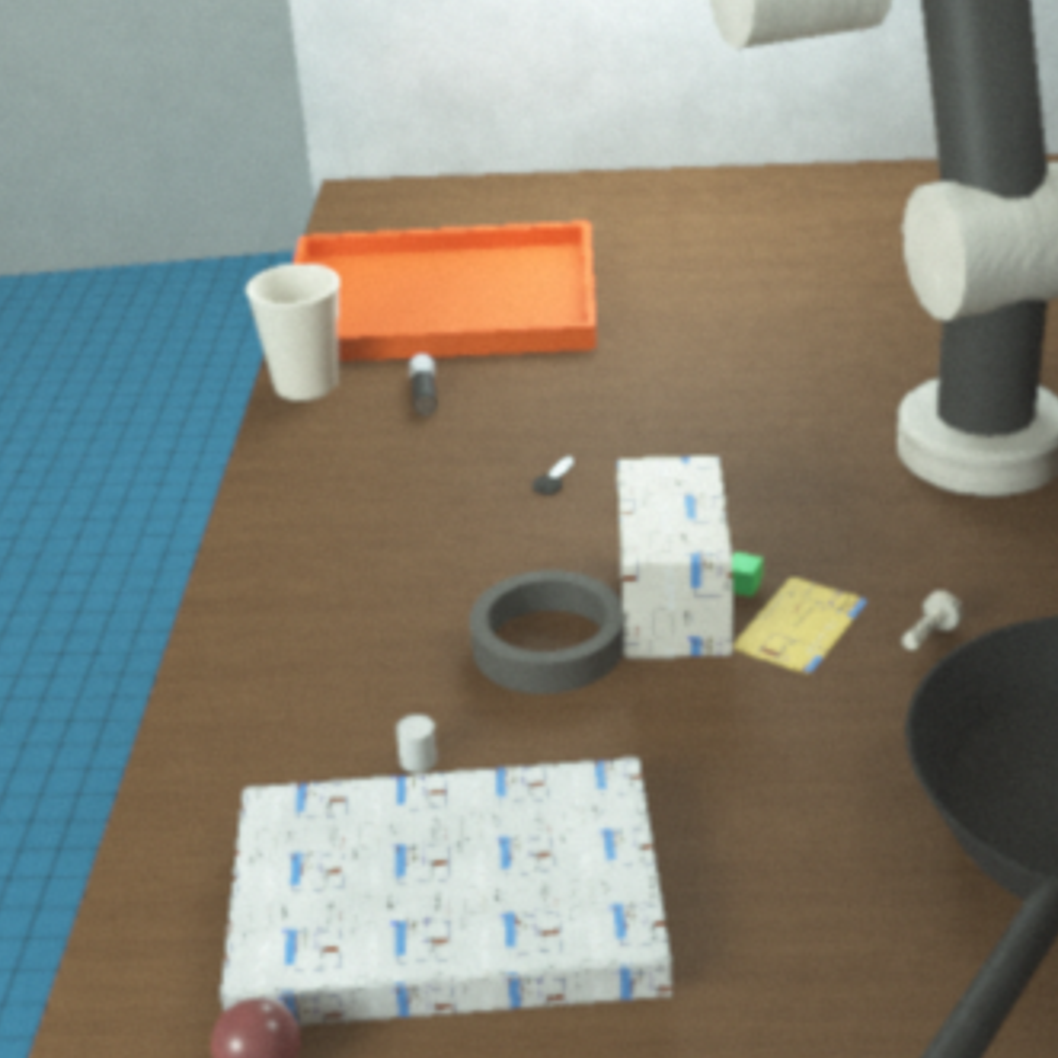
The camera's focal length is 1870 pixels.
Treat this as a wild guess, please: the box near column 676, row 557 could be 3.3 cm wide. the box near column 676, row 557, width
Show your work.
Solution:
Distance: about 114.1 cm
Edges: (621, 559), (730, 554)
Size in pixels = sqrt((730 - 621)^2 + (559 - 554)^2) = 109 px
Actual size = distance * size in pixels / focal length = 114.1 * 109 / 1870 = 6.7 cm
